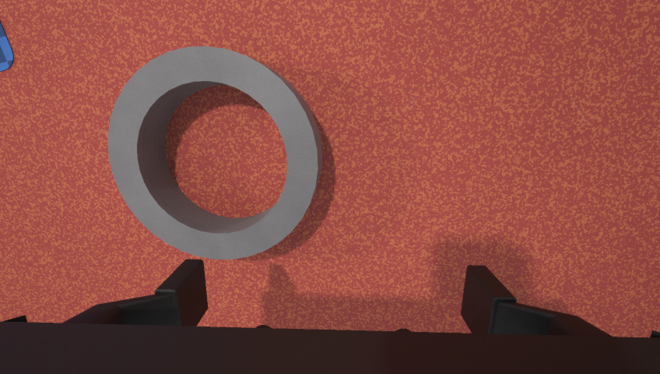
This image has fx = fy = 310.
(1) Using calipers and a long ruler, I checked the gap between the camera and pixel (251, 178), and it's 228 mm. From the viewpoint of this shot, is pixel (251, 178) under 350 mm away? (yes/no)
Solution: Yes.
